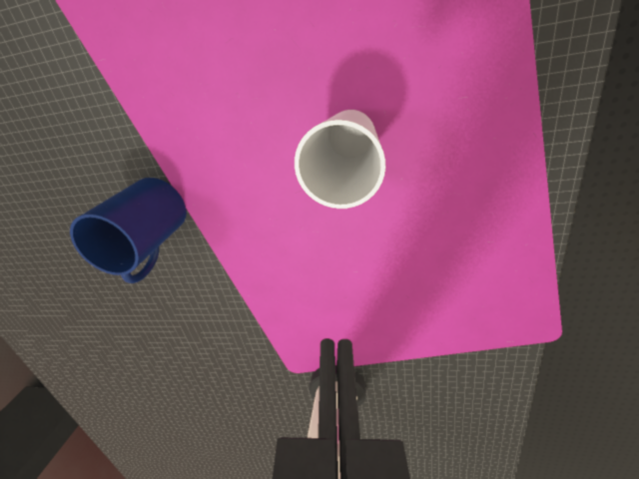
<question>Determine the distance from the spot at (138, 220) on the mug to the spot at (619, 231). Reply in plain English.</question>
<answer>Straight-line distance, the spot at (138, 220) on the mug to the spot at (619, 231): 1.484 metres.</answer>
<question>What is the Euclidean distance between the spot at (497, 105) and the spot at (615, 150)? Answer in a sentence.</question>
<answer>The 3D distance between the spot at (497, 105) and the spot at (615, 150) comes to 1.076 metres.</answer>
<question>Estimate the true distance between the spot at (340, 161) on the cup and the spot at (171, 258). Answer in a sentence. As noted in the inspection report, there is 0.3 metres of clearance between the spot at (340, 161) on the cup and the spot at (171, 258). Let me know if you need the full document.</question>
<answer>Measured in 3D, the distance from the spot at (340, 161) on the cup to the spot at (171, 258) is 0.3 metres.</answer>
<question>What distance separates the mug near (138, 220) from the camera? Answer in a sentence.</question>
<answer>The range from the camera to the mug near (138, 220) is 0.37 metres.</answer>
